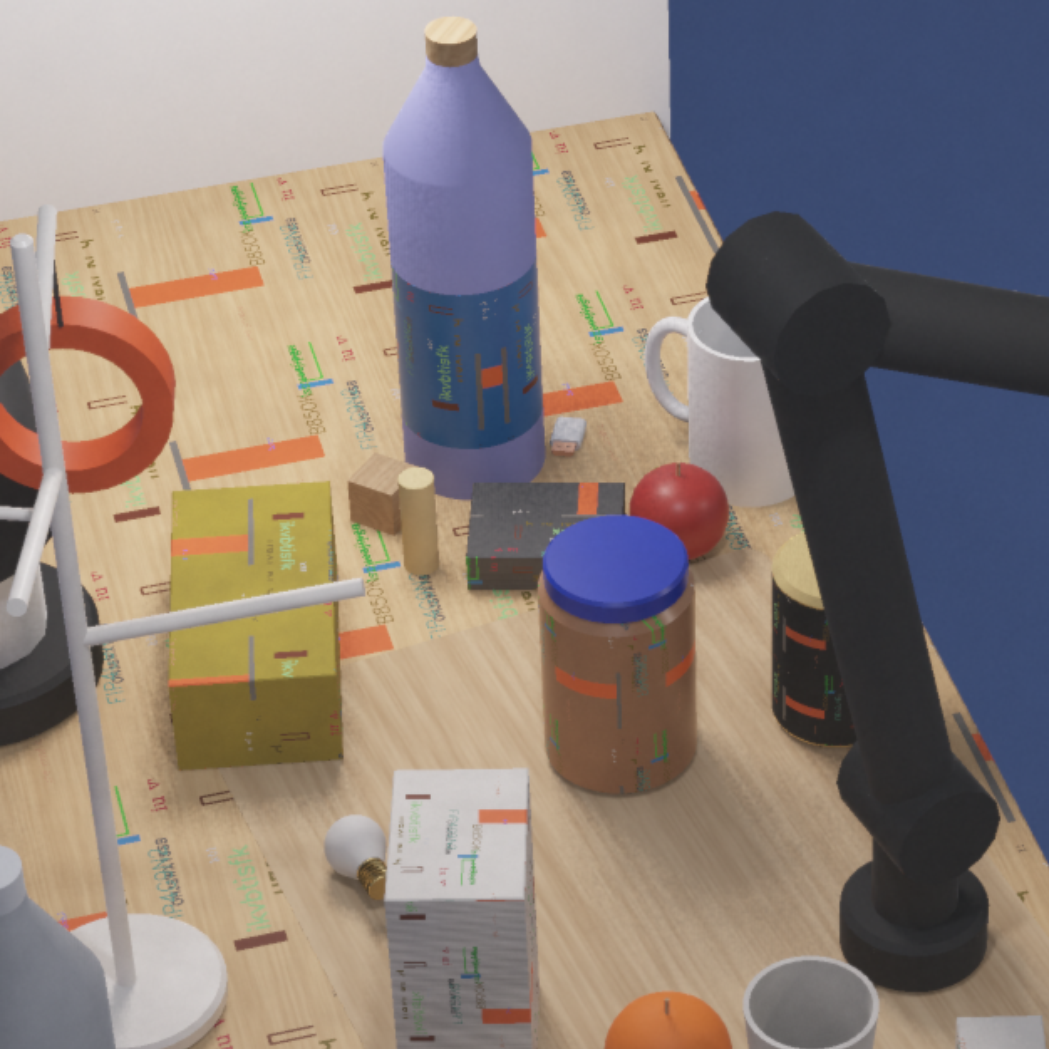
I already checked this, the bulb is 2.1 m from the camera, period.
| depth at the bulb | 2.1 m |
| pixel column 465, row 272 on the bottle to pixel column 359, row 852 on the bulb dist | 0.4 m |
